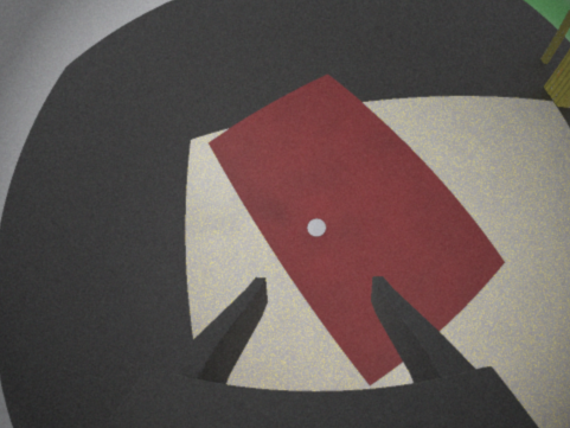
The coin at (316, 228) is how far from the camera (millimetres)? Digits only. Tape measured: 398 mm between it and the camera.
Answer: 398
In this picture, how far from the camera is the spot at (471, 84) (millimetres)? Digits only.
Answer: 1416
